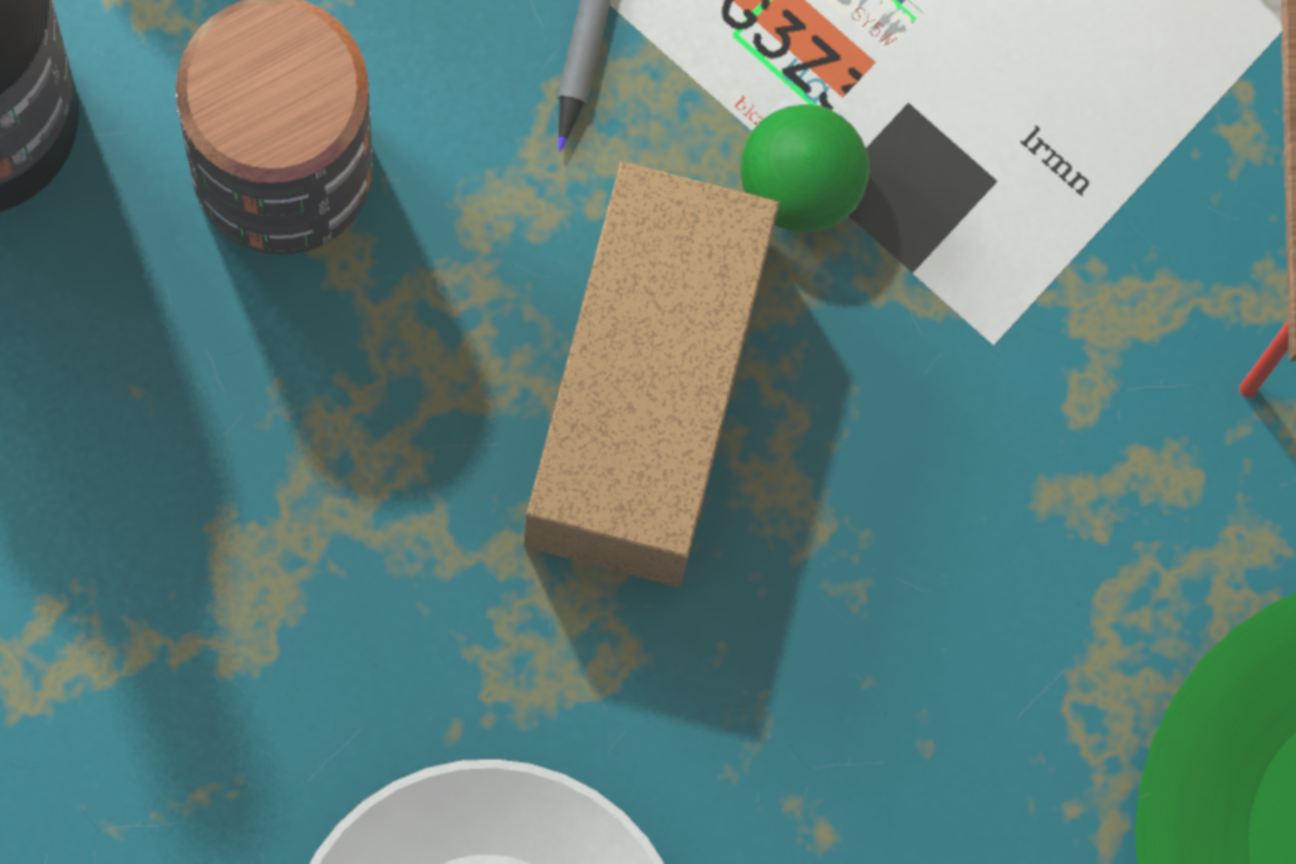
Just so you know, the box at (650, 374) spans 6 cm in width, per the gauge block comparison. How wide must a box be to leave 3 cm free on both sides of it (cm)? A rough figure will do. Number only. 12
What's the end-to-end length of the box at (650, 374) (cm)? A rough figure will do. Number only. 15
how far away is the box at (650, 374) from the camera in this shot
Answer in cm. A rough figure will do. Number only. 198
